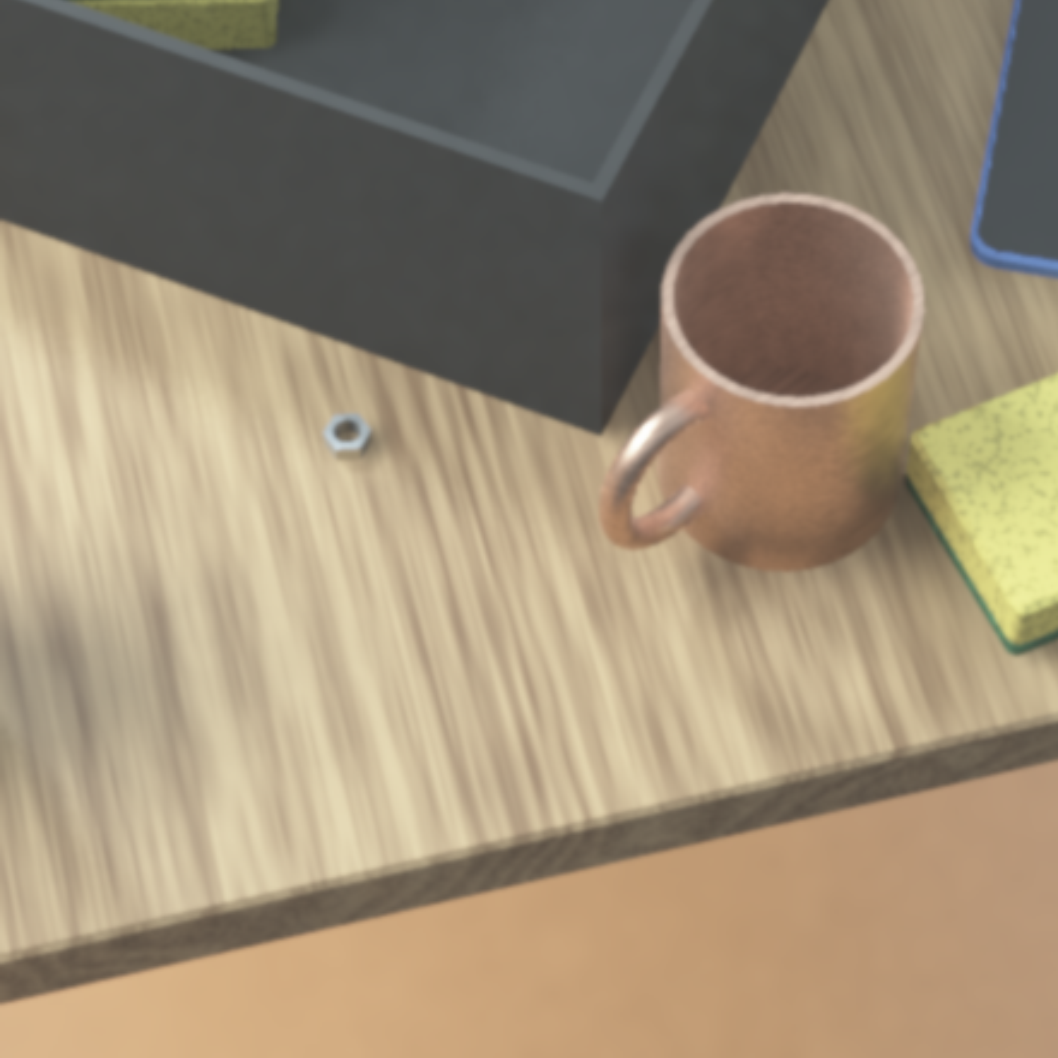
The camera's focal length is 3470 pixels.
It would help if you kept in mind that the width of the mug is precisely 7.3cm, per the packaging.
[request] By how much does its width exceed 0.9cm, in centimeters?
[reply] 6.4
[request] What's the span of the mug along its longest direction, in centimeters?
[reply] 11.4
